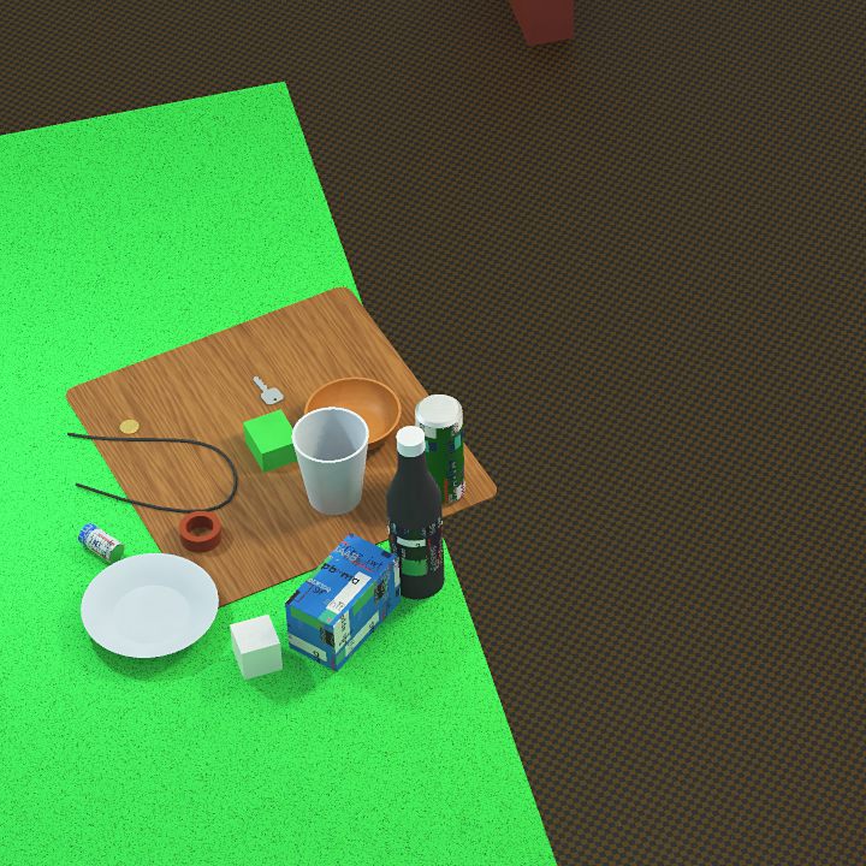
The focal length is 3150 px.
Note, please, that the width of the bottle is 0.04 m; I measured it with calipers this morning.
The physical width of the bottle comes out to 0.04 m.
